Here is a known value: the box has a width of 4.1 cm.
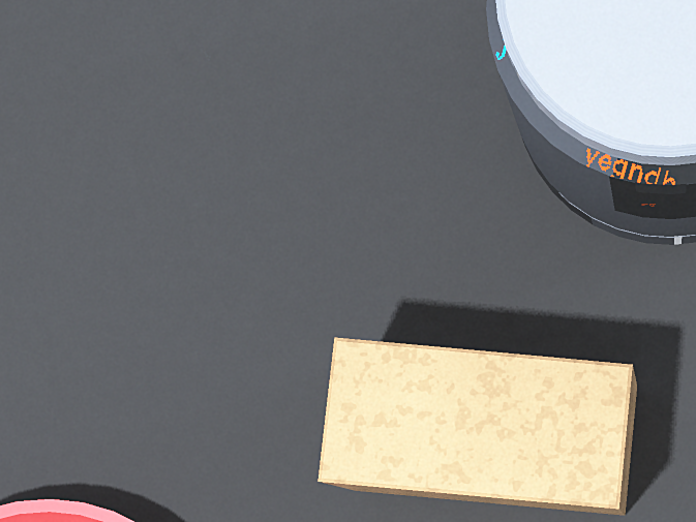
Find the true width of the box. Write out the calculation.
Actual size: about 4.1 cm (given)
No estimate is needed, so the answer is 4.1 cm.
